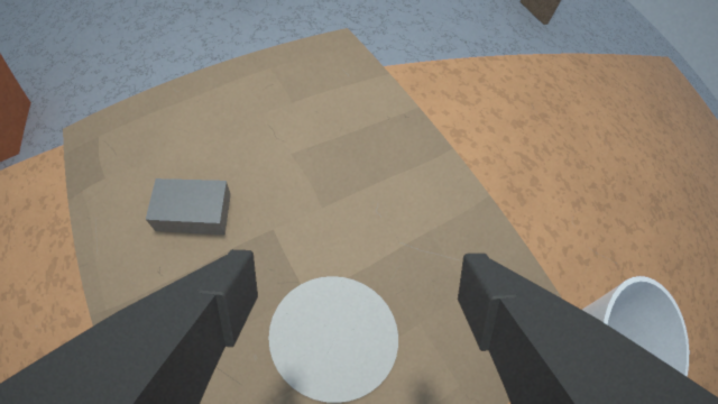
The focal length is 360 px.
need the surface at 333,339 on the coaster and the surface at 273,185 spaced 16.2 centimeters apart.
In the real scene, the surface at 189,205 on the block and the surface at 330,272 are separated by 11 centimeters, point to point.
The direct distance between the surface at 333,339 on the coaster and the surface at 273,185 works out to 12.5 centimeters.
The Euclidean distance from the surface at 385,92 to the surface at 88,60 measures 180 centimeters.
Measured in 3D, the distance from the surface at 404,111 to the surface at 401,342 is 20.8 centimeters.
